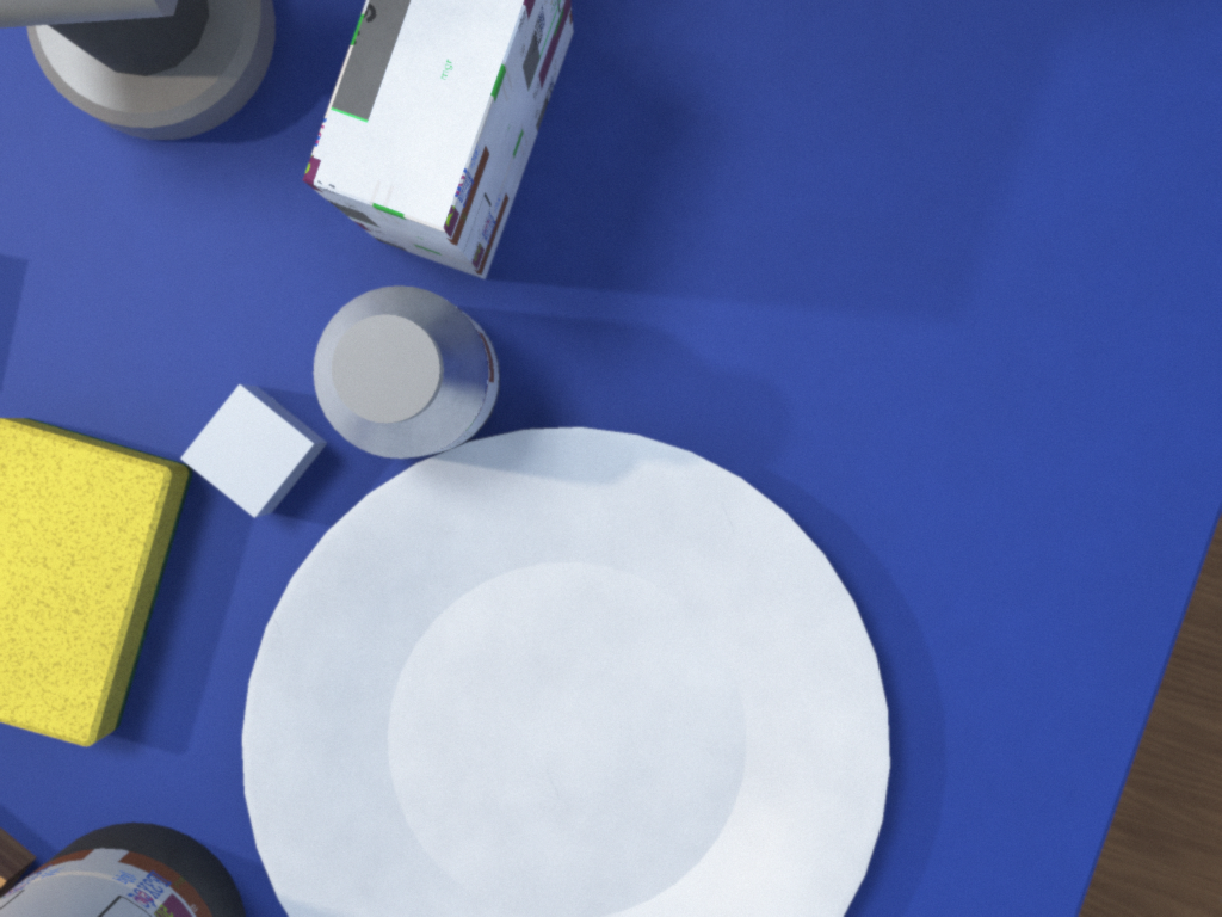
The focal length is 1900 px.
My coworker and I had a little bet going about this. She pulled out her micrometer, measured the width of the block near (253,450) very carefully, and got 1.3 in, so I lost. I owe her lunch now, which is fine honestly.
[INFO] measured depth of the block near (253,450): 24.2 in
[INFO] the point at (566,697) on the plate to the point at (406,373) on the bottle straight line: 6.4 in
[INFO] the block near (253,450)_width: 1.3 in
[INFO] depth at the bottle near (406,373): 20.7 in
